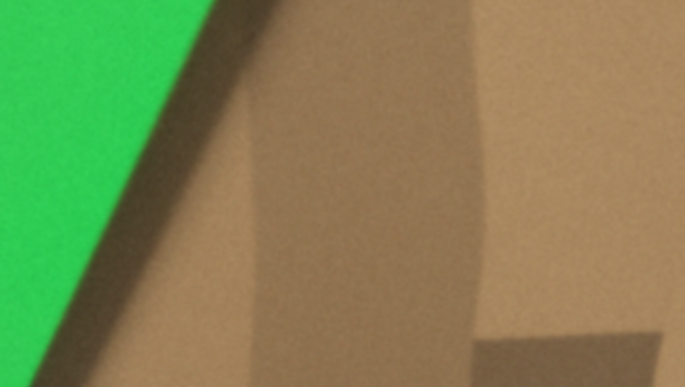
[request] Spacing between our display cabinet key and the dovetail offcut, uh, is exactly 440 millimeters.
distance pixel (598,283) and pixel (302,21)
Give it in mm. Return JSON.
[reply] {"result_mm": 40}
